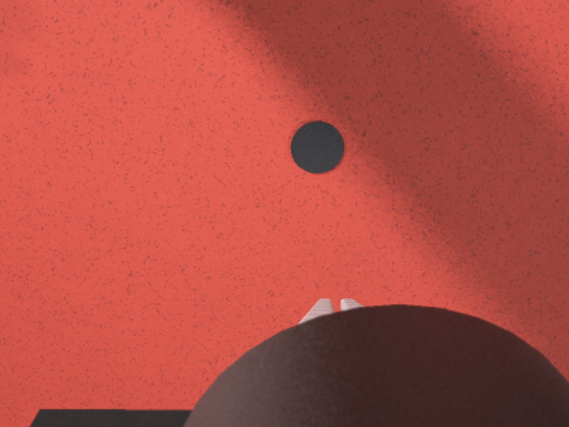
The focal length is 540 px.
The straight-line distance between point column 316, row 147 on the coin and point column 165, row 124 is 2.7 inches.
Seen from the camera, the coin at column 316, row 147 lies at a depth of 9.3 inches.
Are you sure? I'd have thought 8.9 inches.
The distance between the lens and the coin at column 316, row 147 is 9.3 inches.
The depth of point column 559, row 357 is 10.9 inches.
